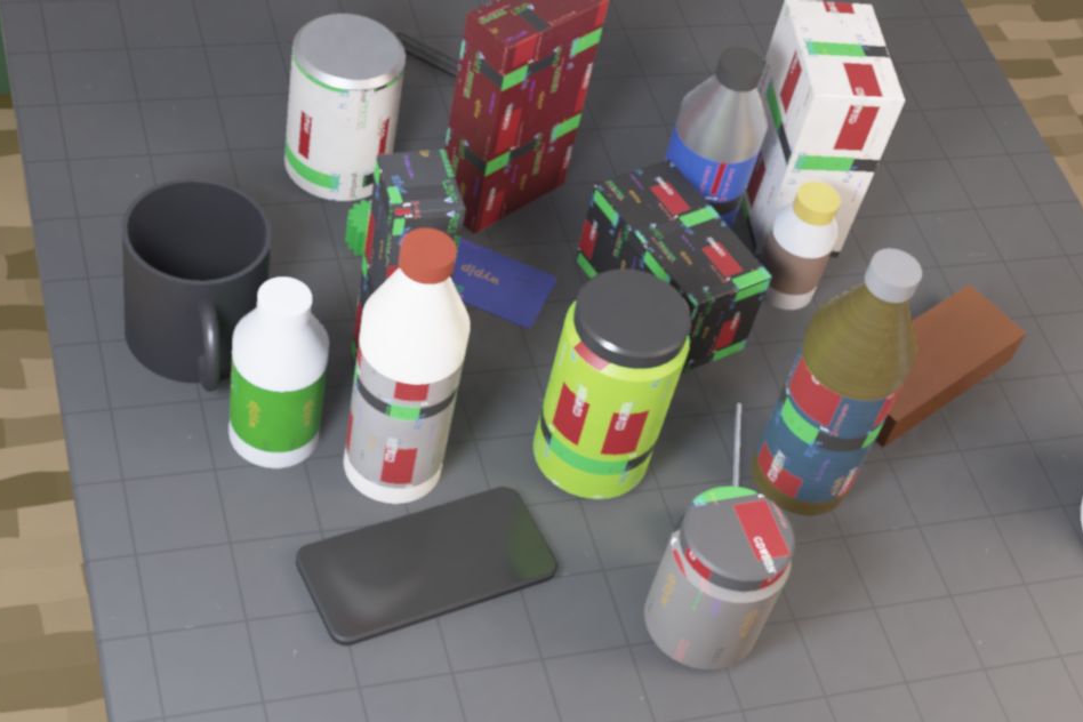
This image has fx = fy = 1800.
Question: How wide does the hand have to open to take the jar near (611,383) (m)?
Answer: 0.072 m

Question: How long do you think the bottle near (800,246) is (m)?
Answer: 0.095 m

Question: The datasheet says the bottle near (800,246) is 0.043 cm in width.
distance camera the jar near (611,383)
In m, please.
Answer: 1.044 m

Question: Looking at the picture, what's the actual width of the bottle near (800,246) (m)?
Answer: That 0.043 cm doesn't fit this picture. I'd estimate 0.043 m.

